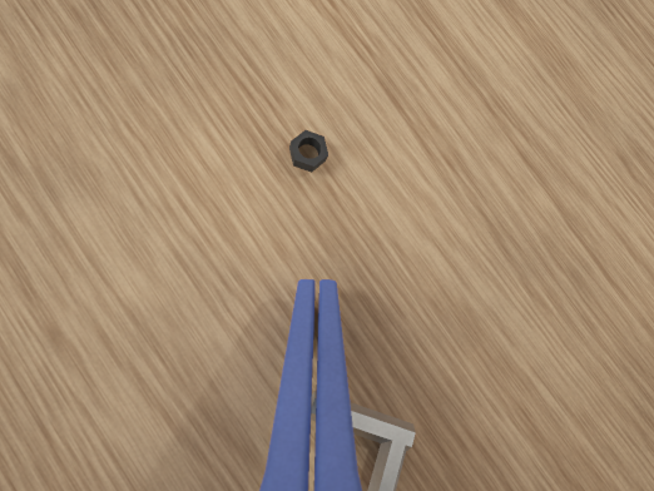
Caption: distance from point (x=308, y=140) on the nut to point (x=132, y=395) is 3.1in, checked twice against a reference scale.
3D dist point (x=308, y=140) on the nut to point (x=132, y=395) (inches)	3.1
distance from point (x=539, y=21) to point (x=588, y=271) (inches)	3.4
